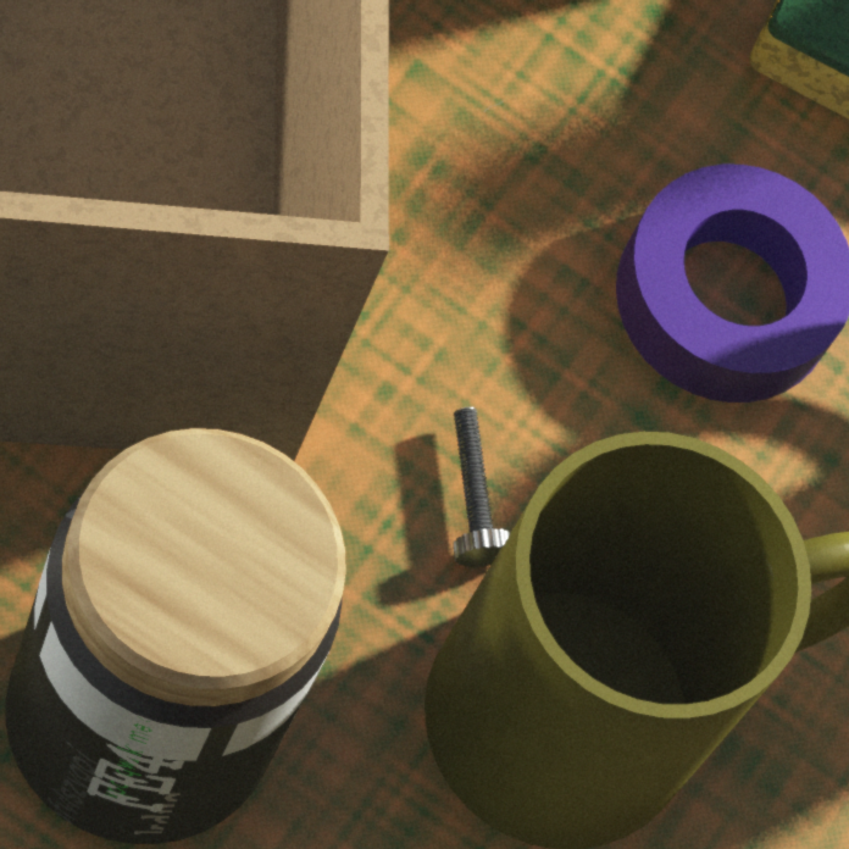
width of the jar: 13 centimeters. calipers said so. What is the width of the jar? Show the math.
Actual size = 13.0 cm, as given
Answer: 13.0 cm
